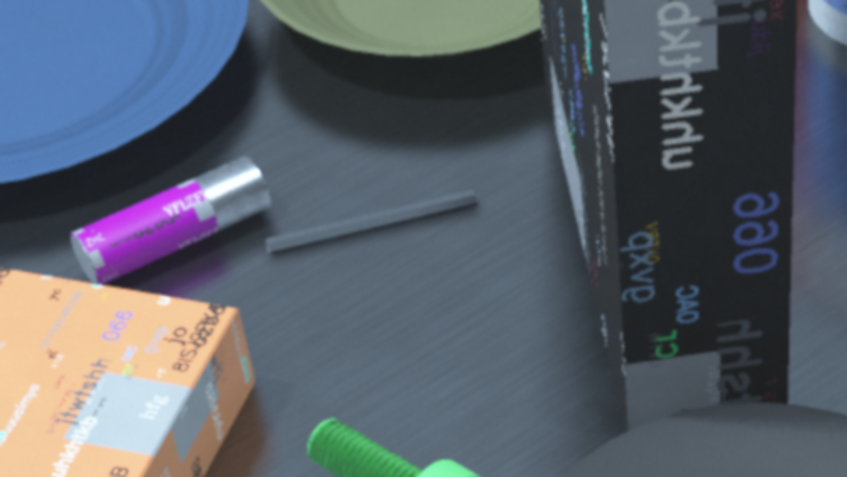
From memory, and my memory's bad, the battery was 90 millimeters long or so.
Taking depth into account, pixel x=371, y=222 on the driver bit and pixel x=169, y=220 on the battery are 72 millimeters apart.
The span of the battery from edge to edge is 20 millimeters.
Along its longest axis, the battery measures 72 millimeters.
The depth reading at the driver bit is 796 millimeters.
